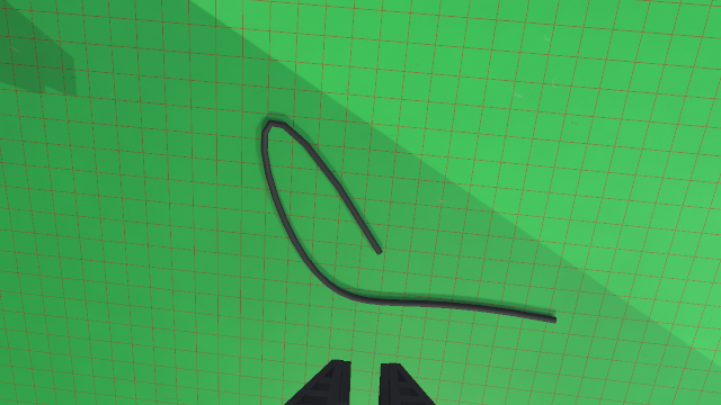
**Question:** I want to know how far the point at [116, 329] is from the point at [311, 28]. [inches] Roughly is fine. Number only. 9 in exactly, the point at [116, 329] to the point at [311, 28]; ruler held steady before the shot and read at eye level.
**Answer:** 9

